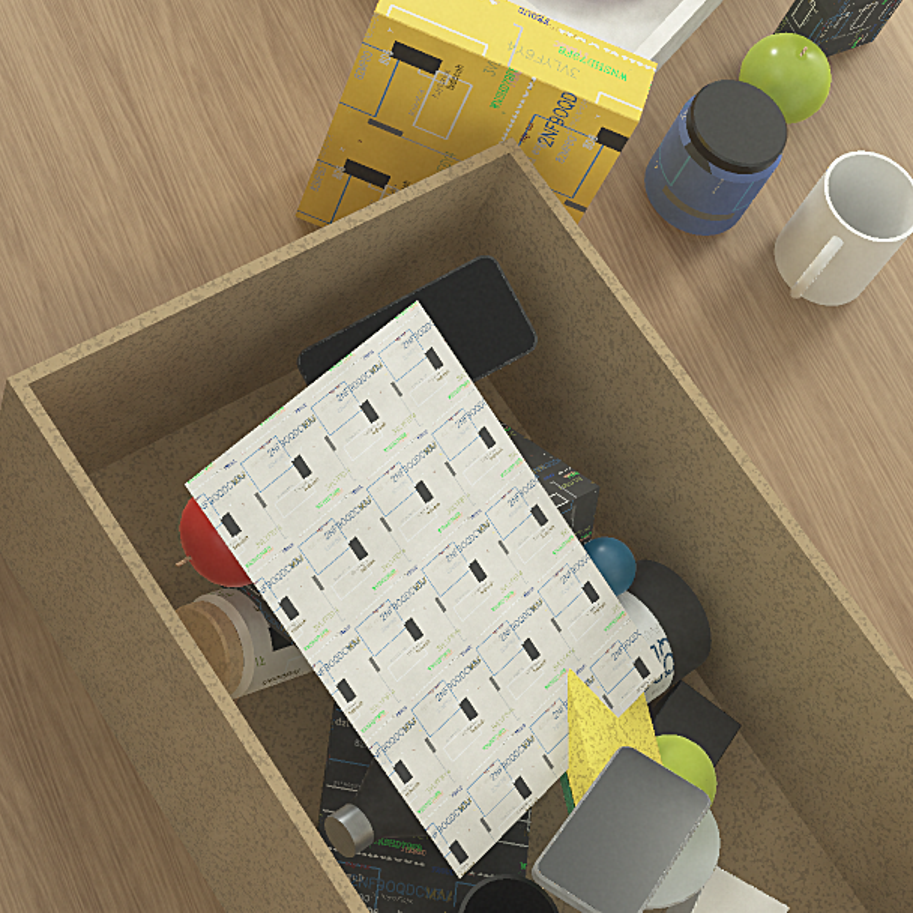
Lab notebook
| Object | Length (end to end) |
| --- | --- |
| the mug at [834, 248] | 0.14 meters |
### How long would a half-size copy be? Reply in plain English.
That comes to 0.07 meters.

